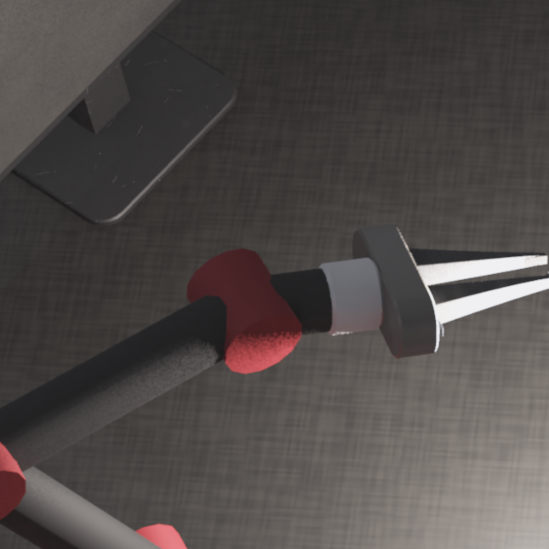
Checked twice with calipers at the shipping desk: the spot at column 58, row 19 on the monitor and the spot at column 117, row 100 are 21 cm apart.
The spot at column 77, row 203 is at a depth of 363 cm.
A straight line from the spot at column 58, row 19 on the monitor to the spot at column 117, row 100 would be 21 cm long.
